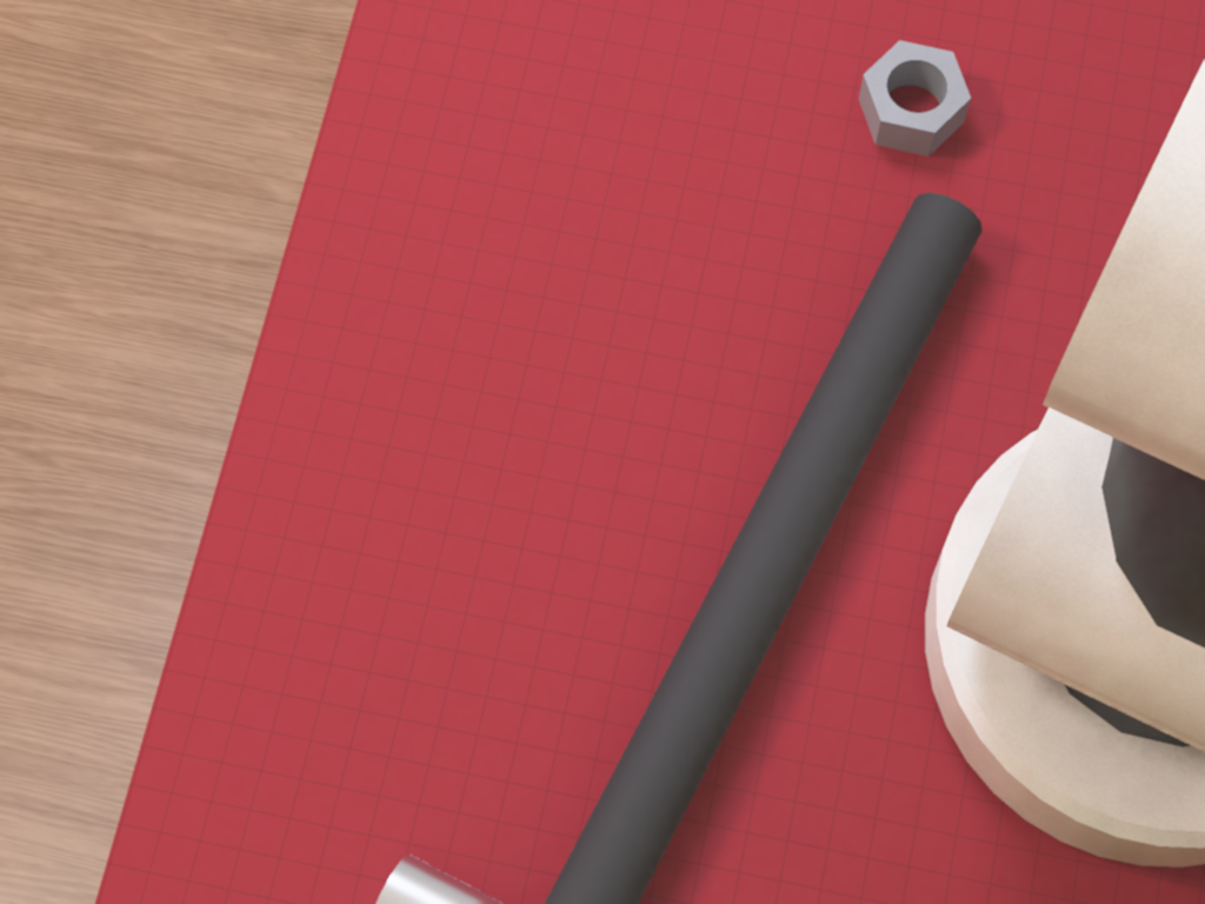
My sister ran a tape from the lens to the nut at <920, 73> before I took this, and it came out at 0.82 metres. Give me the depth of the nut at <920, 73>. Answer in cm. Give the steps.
Depth = 82.0 cm (your figure)
So the depth is 82.0 cm.
